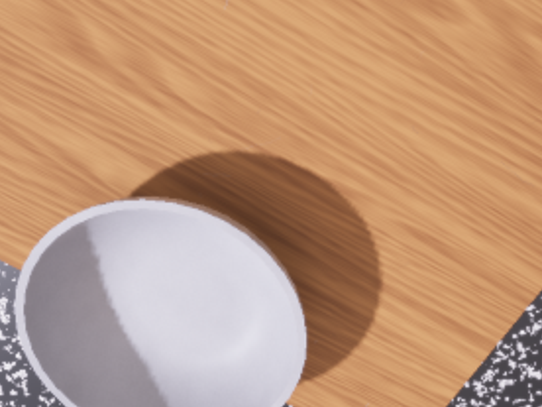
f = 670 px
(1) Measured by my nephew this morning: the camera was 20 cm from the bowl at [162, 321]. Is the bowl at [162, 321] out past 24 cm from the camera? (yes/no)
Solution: no
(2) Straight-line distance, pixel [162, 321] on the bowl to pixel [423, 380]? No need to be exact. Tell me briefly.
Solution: It comes to 8 cm.
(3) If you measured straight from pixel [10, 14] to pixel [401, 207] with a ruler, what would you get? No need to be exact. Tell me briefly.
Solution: 11 cm
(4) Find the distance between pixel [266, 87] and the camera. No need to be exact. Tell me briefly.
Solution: 17 cm.
